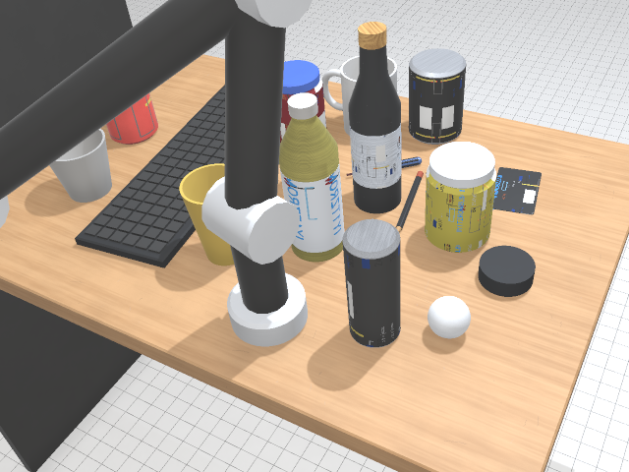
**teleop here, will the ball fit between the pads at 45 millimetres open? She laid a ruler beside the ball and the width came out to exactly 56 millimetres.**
no

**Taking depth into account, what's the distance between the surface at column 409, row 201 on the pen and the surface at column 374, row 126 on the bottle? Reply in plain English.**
In the real scene, the surface at column 409, row 201 on the pen and the surface at column 374, row 126 on the bottle are separated by 173 millimetres, point to point.

